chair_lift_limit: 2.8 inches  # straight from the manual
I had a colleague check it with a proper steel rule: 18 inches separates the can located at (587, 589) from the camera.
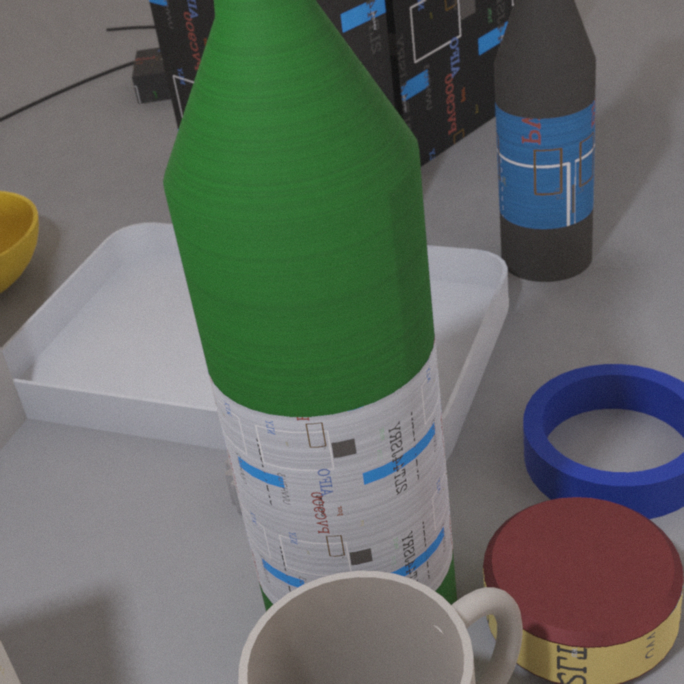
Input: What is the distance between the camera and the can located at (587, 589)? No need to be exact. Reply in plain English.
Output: Measured from the camera, the can located at (587, 589) is 18 inches away.
